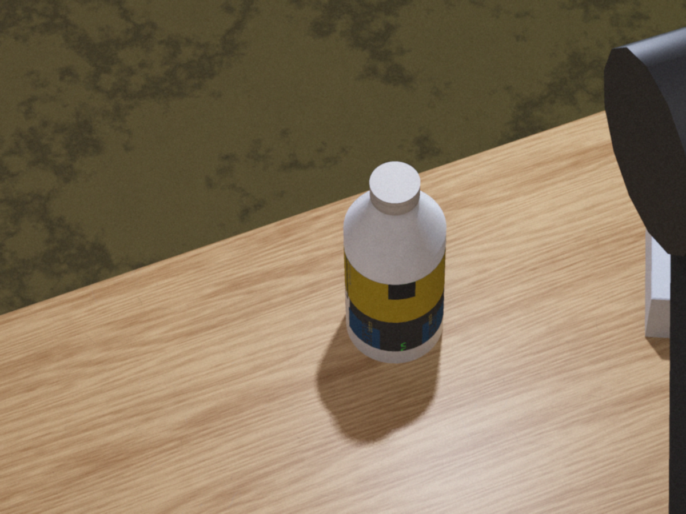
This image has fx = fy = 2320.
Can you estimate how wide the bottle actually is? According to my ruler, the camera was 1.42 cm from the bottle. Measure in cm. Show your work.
1.42 cm can't be right, so I'll go by the picture.
Distance ≈ 141.9 cm
Endpoints: (344, 262), (445, 262)
Size in pixels = 445 - 344 = 101 px
Real size = distance · size in pixels / focal length = 141.9 · 101 / 2320 = 6.2 cm
